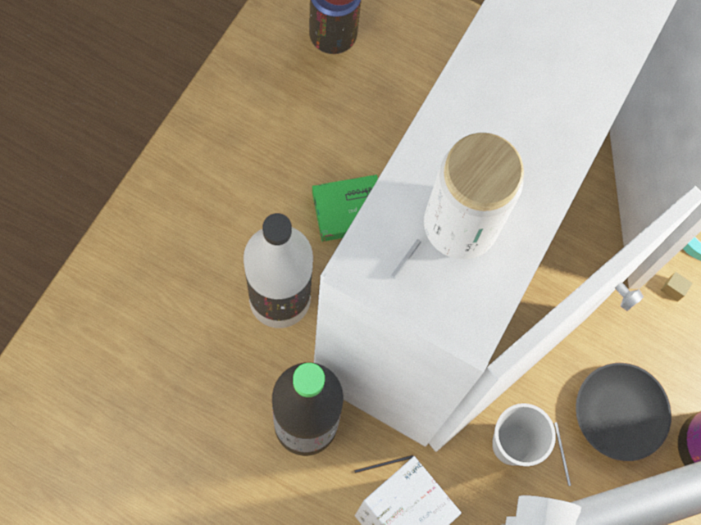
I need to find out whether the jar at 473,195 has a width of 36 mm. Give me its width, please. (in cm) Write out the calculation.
Distance ≈ 94.3 cm
Edge pixels: (437, 177), (509, 213)
Span in pixels = √((509 − 437)² + (213 − 177)²) = 80 px
Focal length ≈ 1220 px
True span = distance × span in pixels ÷ focal length = 94.3 × 80 ÷ 1220 = 6.2 cm
